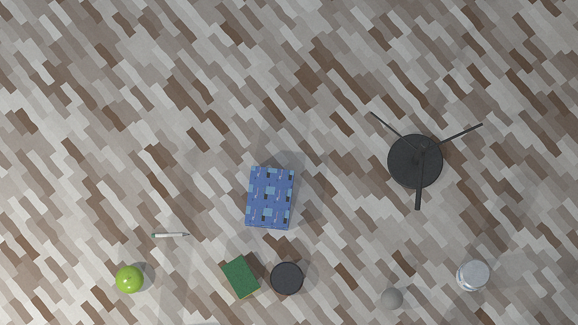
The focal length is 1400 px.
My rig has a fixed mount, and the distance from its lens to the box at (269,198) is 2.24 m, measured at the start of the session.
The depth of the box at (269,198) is 2.24 m.
